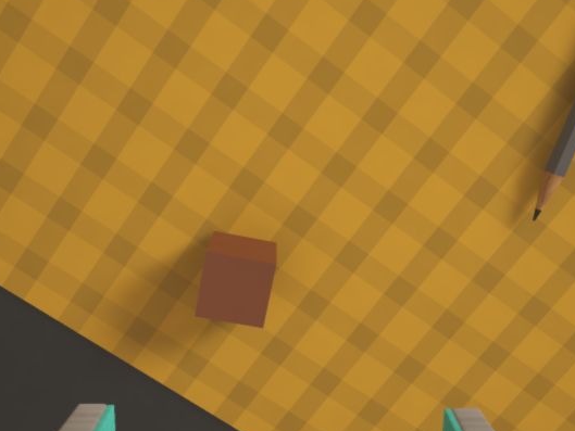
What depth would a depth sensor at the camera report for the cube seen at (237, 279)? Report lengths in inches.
8.7

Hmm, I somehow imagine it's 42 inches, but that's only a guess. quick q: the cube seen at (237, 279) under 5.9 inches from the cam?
No

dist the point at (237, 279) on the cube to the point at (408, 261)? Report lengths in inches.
3

